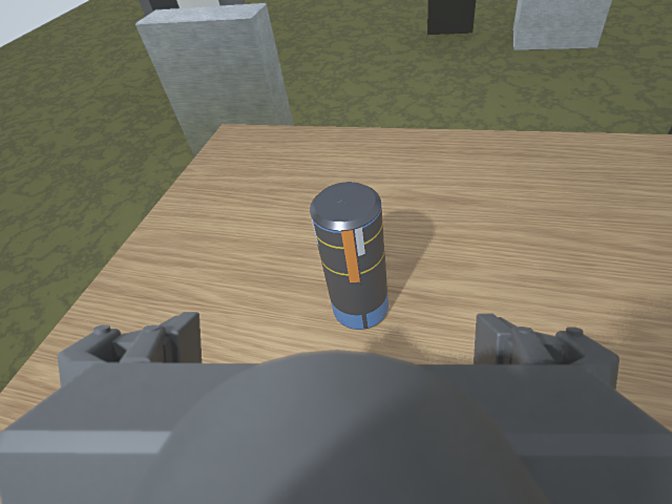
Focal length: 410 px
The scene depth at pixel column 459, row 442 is 44 millimeters.
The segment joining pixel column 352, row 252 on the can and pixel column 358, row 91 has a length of 2397 millimeters.
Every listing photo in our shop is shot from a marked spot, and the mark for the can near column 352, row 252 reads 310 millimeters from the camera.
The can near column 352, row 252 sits 310 millimeters from the camera.
